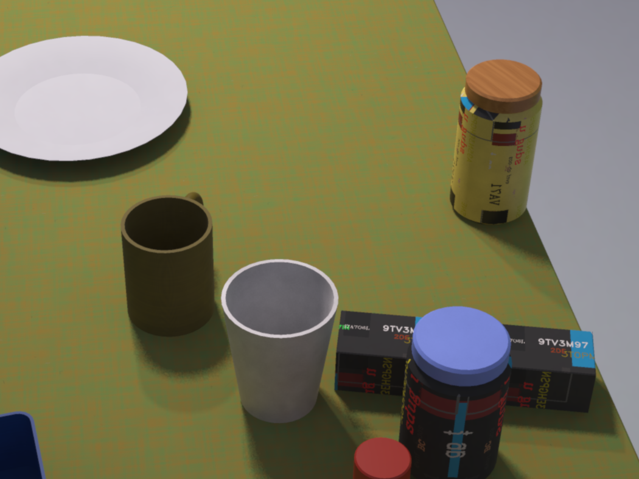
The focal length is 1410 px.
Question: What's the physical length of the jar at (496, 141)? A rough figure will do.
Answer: It's about 14 cm long.

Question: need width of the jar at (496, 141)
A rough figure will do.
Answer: 7 cm

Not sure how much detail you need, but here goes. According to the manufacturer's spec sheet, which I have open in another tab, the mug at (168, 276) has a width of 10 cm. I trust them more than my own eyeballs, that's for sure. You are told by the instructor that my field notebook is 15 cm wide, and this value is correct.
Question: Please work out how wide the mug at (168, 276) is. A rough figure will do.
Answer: 10 cm wide.

